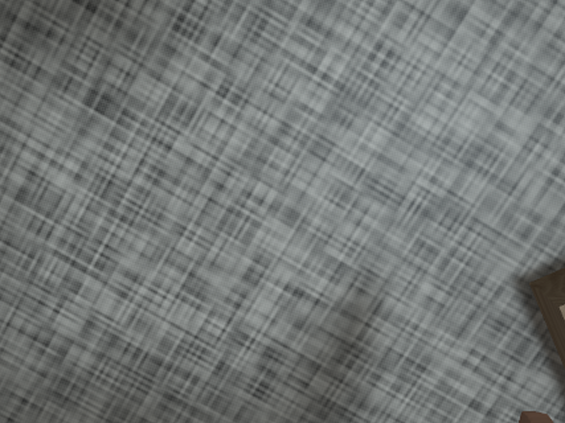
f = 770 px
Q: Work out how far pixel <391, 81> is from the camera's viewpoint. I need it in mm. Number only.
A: 175
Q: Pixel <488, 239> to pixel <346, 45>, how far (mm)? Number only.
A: 56
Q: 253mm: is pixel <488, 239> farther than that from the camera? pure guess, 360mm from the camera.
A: No
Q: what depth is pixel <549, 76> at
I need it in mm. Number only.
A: 176
